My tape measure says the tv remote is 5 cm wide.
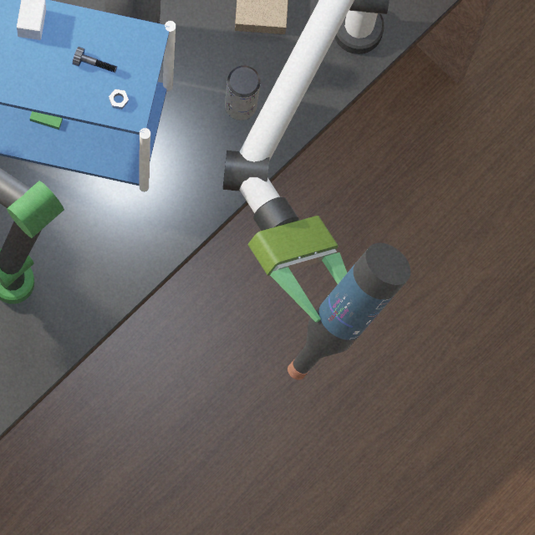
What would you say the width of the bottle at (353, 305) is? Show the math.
Distance from the camera ≈ 402.7 cm
Edges: (326, 297), (364, 330)
Span in the image = √((364 − 326)² + (330 − 297)²) = 50 px
Focal length ≈ 2660 px
Actual span = distance from the camera × span in the image / focal length = 402.7 × 50 / 2660 = 7.6 cm
